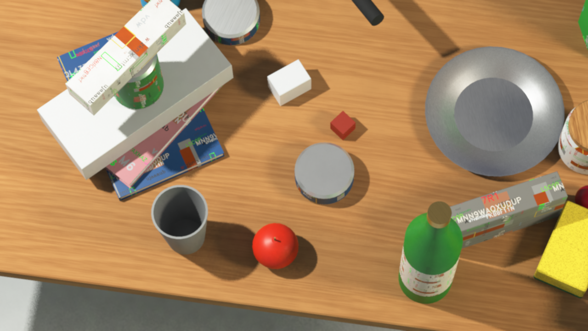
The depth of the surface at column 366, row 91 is 2.46 m.
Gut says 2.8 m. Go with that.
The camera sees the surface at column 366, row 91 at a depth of 2.46 m.
